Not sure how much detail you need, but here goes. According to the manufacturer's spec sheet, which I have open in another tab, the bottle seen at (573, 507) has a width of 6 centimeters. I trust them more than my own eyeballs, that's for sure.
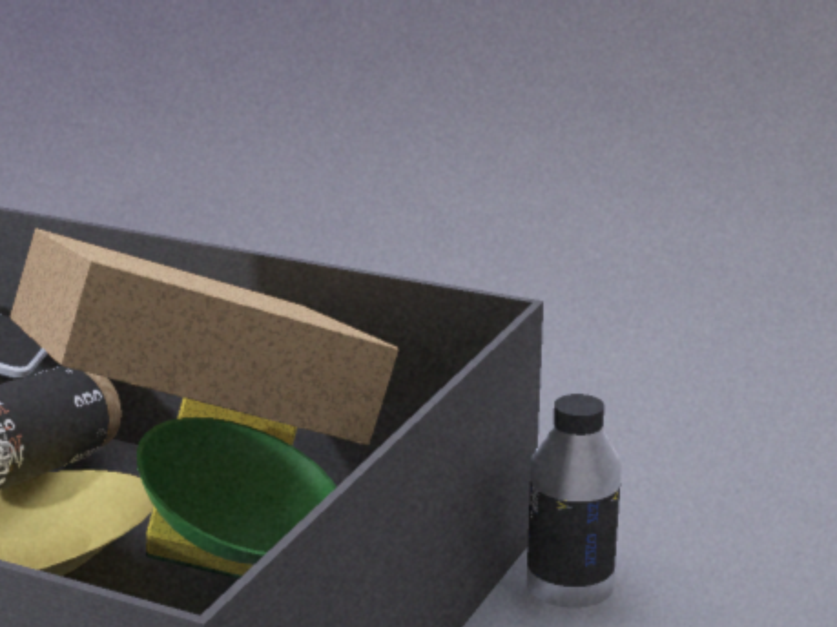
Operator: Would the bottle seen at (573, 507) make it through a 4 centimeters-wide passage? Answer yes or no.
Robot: no
